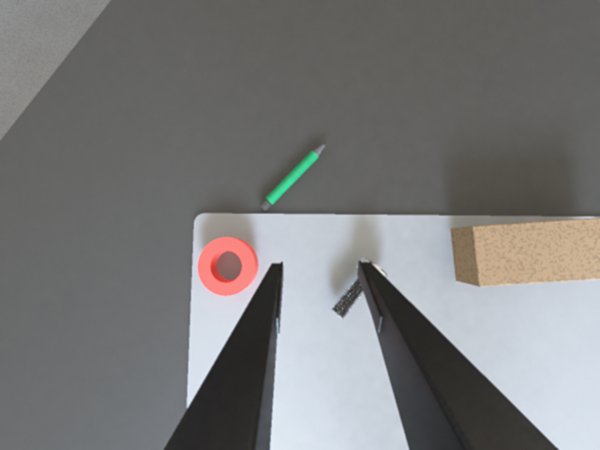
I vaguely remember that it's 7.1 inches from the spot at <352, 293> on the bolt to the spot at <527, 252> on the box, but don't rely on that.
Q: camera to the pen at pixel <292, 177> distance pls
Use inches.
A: 11.1
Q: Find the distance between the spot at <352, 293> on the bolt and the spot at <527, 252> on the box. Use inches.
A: 6.2
